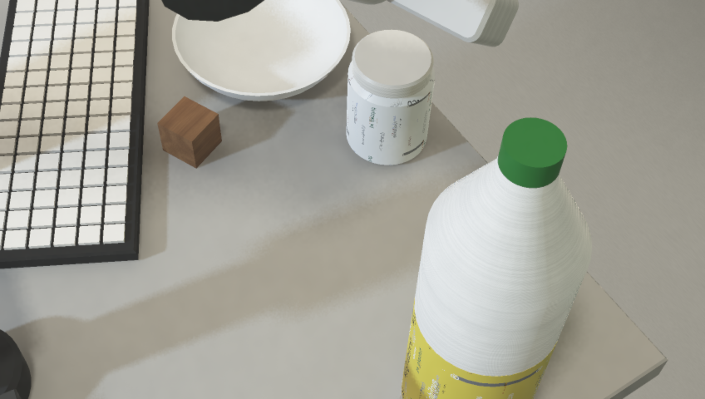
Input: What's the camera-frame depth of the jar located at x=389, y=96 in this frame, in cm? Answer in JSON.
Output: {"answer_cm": 76.3}
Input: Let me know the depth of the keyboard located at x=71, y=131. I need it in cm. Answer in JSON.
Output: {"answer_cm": 82.7}
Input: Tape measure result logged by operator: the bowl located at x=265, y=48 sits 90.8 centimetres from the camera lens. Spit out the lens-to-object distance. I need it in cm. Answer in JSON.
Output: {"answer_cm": 90.8}
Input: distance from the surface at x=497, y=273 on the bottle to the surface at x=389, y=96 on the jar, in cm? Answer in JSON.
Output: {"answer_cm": 30.7}
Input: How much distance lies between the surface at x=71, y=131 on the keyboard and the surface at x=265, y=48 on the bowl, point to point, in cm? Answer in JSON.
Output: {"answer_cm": 19.5}
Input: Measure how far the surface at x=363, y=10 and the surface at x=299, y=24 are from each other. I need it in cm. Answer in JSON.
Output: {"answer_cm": 122.6}
